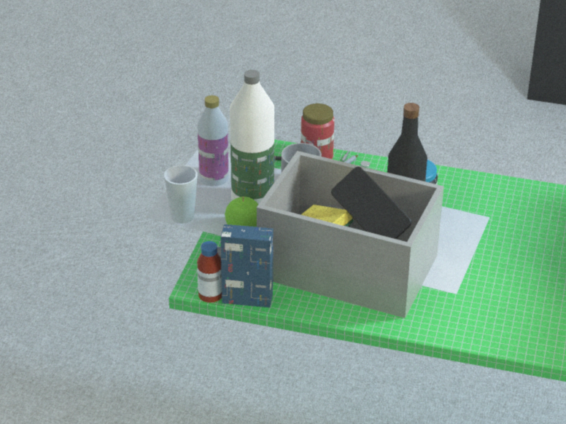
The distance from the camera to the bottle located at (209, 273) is 2.5 metres.
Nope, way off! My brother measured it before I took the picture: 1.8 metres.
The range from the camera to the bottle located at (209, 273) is 1.8 metres.
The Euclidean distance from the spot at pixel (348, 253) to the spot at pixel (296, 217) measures 0.08 metres.
